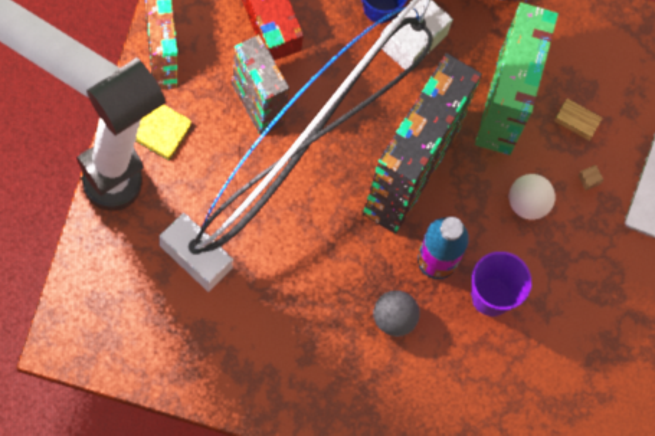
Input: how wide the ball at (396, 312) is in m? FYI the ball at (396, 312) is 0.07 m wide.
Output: 0.07
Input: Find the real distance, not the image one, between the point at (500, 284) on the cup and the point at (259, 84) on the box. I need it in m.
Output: 0.51
